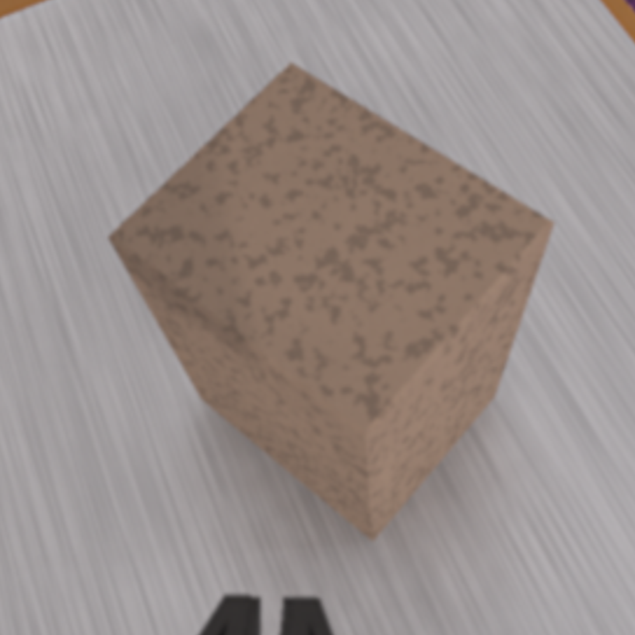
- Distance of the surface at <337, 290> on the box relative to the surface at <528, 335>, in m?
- about 0.11 meters
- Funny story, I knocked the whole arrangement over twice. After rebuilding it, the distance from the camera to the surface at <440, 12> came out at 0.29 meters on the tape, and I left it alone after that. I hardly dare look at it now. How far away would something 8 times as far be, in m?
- 2.32 meters
